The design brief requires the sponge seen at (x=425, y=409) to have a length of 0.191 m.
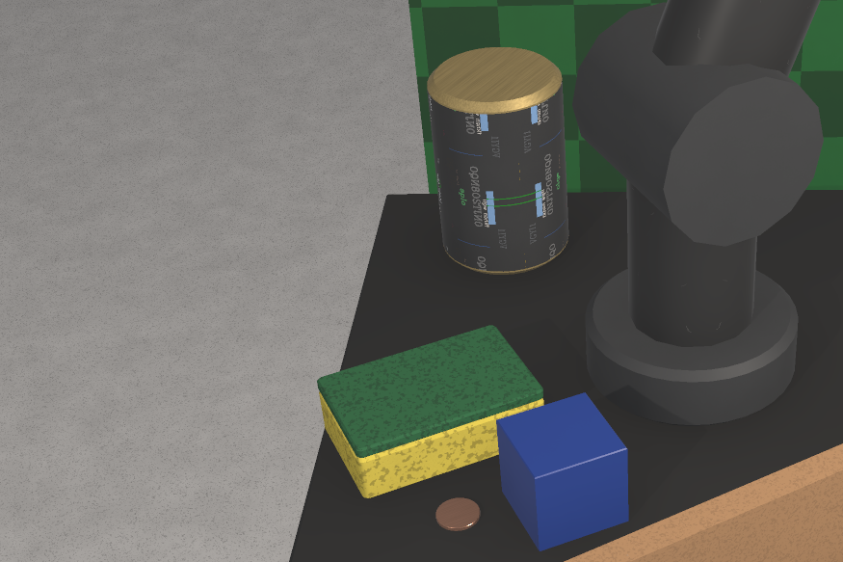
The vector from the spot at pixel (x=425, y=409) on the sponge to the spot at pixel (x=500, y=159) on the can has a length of 0.165 m.
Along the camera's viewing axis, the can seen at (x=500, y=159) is 0.8 m out.
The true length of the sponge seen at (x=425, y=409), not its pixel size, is 0.101 m.
